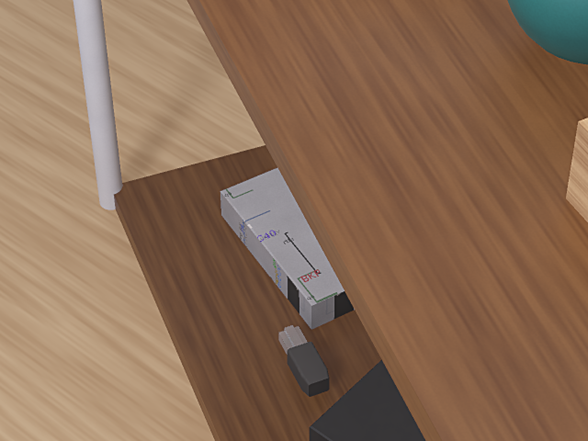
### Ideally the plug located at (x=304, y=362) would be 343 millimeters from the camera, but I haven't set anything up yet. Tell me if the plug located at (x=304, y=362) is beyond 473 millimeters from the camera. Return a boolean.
true

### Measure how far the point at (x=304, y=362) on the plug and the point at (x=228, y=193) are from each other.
approx. 128 millimeters

